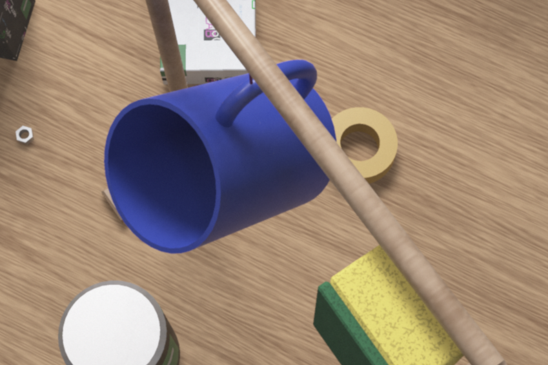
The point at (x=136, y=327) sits 74.9 cm from the camera.
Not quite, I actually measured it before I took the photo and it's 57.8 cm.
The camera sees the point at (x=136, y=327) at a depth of 57.8 cm.
